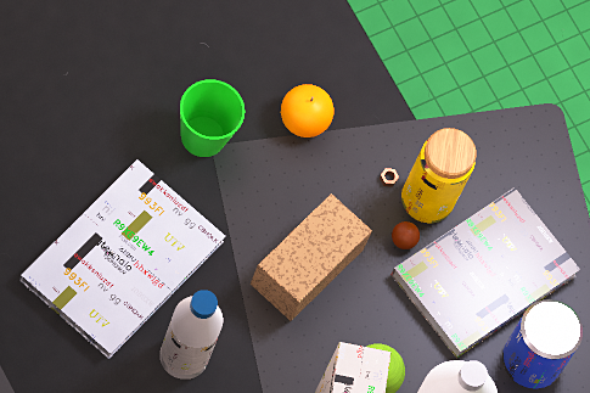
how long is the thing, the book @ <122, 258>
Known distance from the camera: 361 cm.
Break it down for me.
Depth ≈ 361.0 cm (your figure)
Opposite edges: (64, 318), (181, 198)
Apparent size = sqrt((181 - 64)^2 + (318 - 198)^2) = 168 px
Focal length ≈ 3700 px
True size = depth * apparent size / focal length = 361.0 * 168 / 3700 = 16.4 cm
